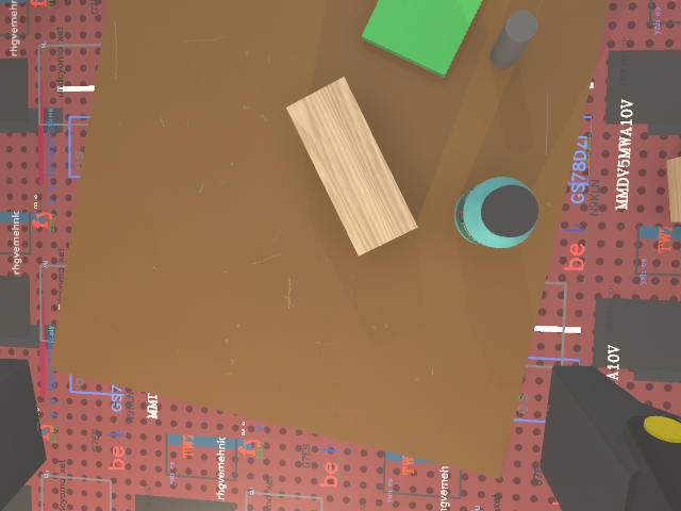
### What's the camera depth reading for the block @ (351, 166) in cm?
33.6cm

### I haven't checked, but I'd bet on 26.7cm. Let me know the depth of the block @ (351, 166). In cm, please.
33.6cm

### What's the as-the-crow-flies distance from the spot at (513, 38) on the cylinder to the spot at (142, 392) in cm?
38.3cm

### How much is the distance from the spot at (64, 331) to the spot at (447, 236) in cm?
32.3cm

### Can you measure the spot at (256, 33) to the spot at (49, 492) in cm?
41.8cm

